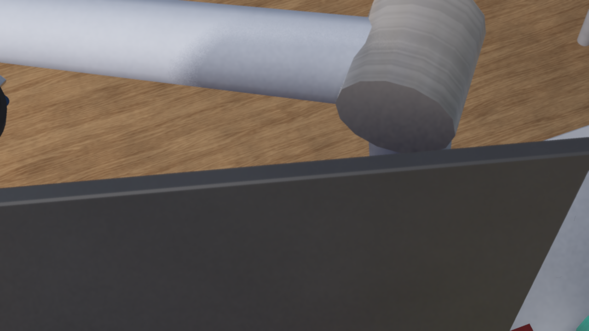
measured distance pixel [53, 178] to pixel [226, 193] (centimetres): 153.6
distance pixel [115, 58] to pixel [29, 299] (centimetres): 18.1
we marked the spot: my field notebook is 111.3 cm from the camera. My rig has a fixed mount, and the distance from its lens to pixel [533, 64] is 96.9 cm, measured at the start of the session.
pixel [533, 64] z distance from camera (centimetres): 96.9
